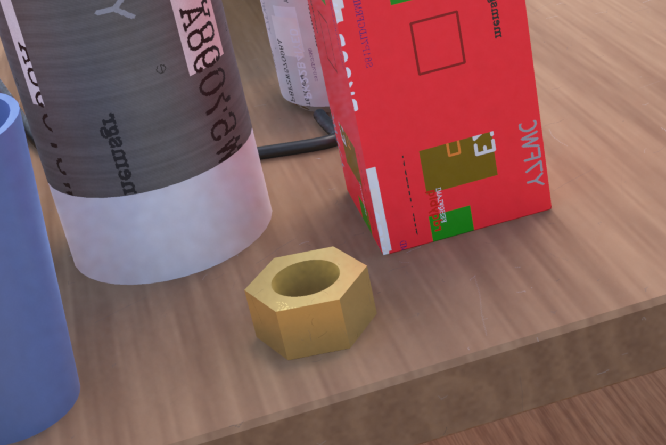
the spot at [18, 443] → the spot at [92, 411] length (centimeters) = 3
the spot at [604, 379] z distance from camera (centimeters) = 45
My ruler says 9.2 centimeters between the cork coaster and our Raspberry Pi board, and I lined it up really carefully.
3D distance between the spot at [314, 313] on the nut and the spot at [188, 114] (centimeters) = 10
